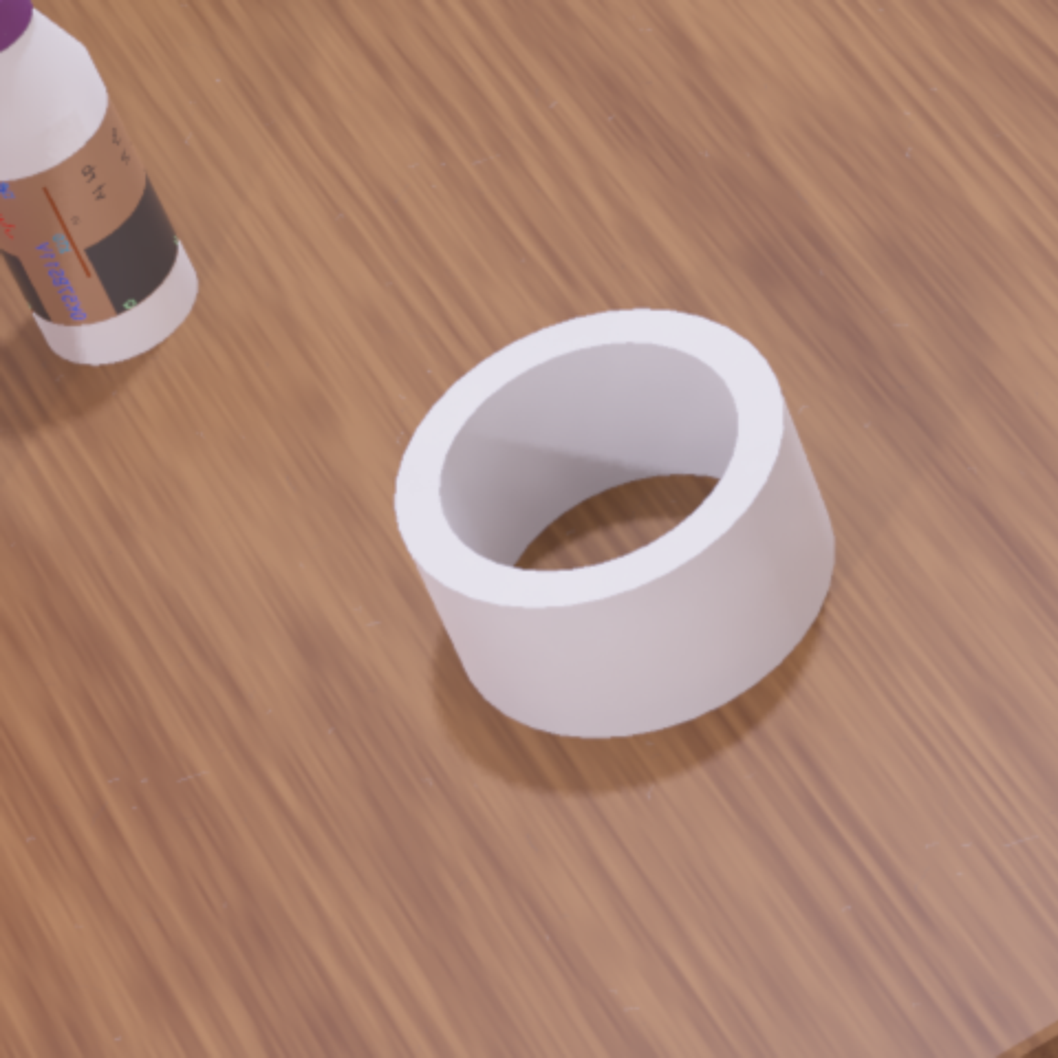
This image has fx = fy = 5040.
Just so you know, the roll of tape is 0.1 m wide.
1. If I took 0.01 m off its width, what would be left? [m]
0.09 m
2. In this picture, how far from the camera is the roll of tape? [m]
1.32 m
